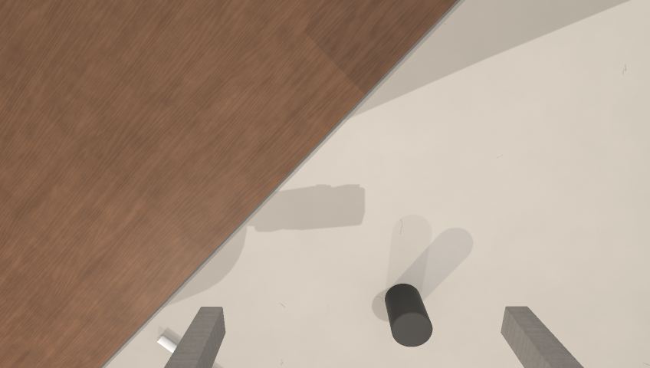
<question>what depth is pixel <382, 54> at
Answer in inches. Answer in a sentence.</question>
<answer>The scene depth at pixel <382, 54> is 34.3 inches.</answer>
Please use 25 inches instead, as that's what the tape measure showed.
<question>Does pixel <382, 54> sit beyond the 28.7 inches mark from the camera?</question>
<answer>no</answer>
